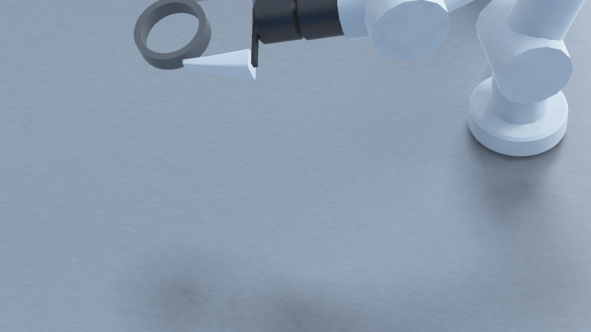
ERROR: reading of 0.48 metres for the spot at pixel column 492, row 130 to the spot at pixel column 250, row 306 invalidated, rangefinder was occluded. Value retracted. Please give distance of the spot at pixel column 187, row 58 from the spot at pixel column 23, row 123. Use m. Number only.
0.36
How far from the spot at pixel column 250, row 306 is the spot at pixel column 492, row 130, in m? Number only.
0.42
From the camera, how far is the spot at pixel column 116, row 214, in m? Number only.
3.83
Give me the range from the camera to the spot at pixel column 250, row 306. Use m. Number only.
3.72
